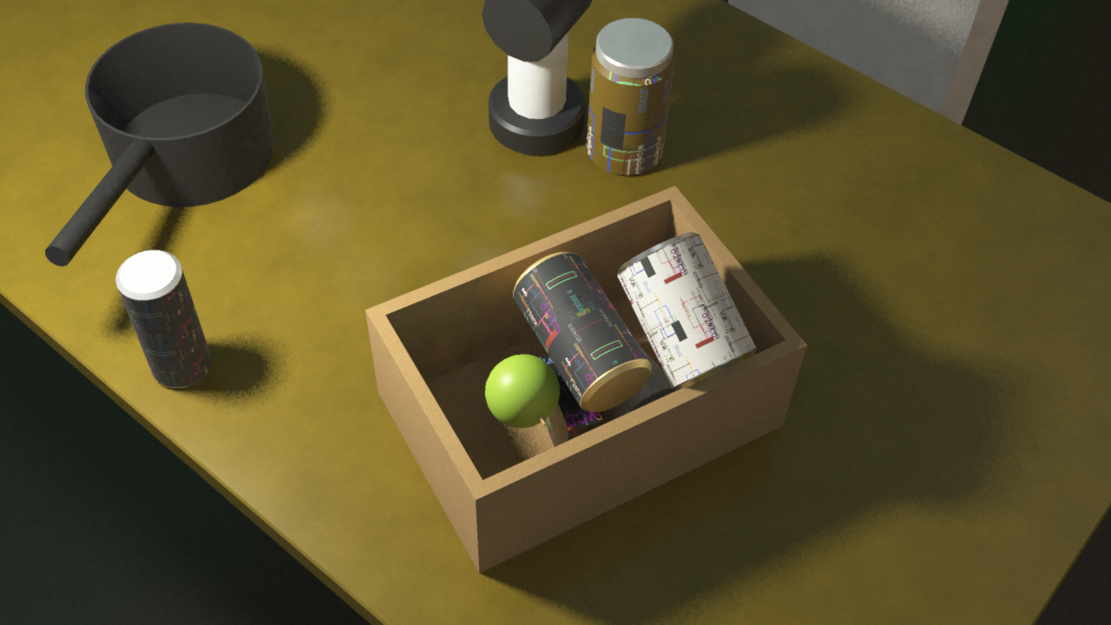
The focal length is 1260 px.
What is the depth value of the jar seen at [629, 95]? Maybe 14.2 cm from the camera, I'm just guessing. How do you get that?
Real span ~ 15.6 cm
Opposite edges: (626, 173), (635, 18)
Apparent span = sqrt((635 - 626)**2 + (173 - 18)**2) = 155 px
Distance = focal length * real span / apparent span = 1260 * 15.6 / 155 = 126.8 cm
